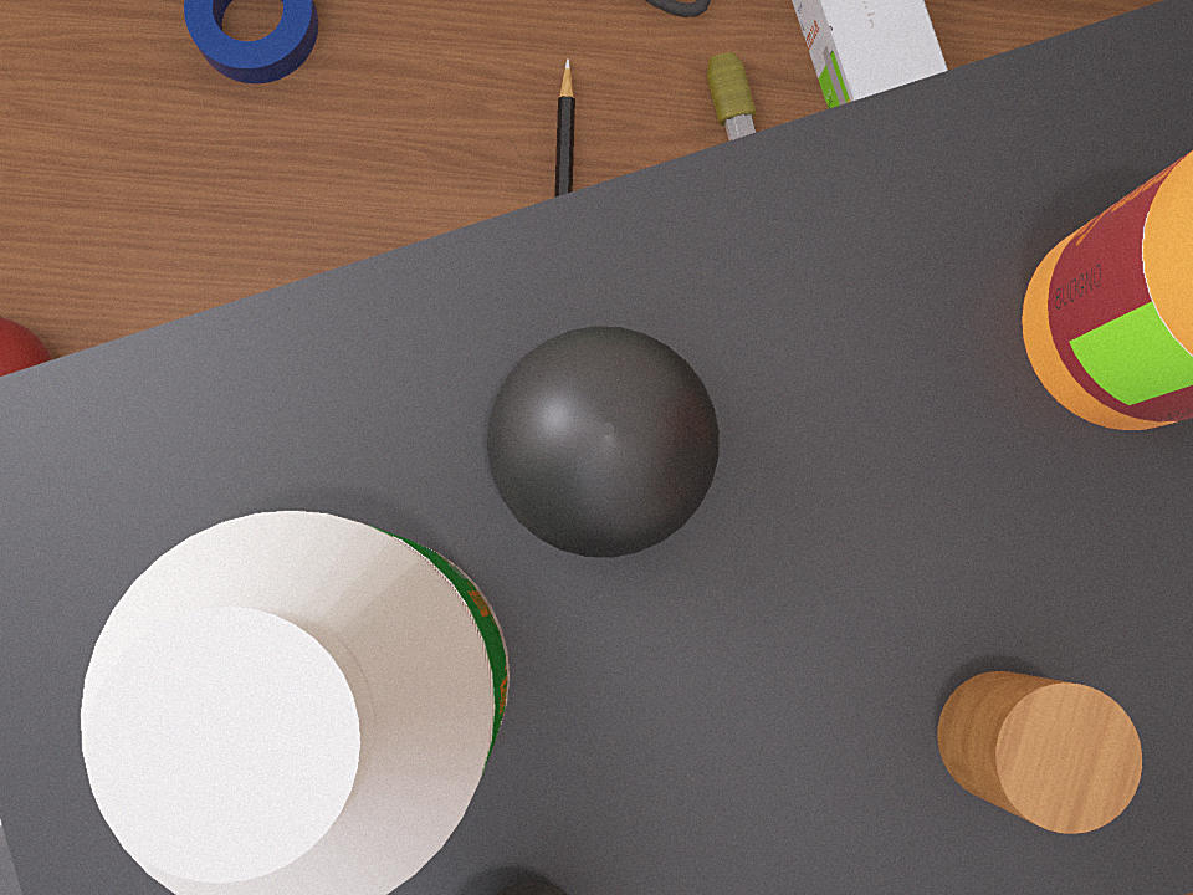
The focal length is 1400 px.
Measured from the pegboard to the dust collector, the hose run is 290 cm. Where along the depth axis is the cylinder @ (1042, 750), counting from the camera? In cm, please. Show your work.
Actual size ~ 2.4 cm
Edges: (1010, 811), (1070, 682)
Size in the image = sqrt((1070 - 1010)**2 + (811 - 682)**2) = 142 px
Depth = focal length * actual size / size in the image = 1400 * 2.4 / 142 = 23.7 cm
